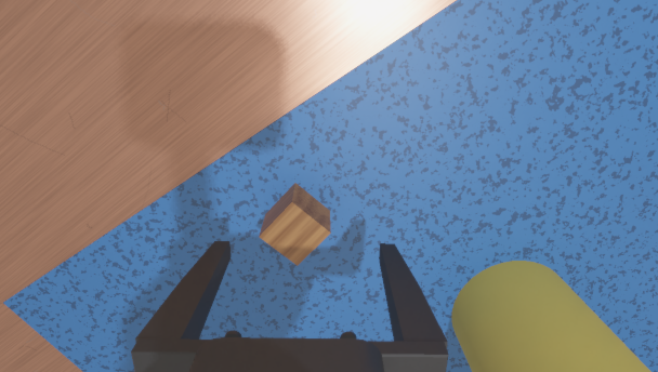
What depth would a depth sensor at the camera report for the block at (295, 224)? about 208 mm
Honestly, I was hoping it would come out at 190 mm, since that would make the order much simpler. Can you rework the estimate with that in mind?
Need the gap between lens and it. about 208 mm
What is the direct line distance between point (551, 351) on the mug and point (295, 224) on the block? about 137 mm
